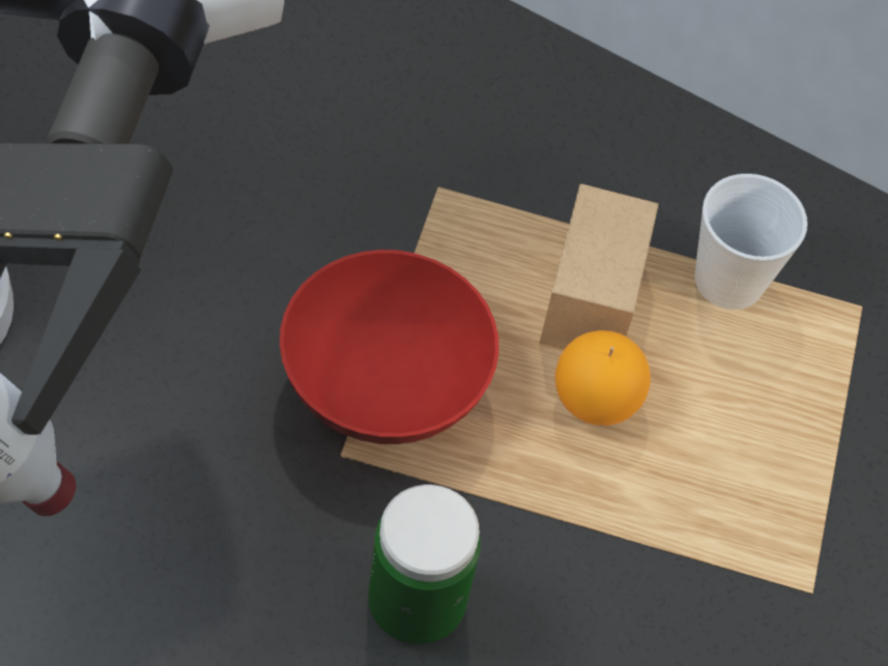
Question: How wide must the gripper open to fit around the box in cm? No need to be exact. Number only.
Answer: 6

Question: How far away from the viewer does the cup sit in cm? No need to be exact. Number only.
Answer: 141

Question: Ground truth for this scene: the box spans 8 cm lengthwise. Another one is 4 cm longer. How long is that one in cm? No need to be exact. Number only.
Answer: 12

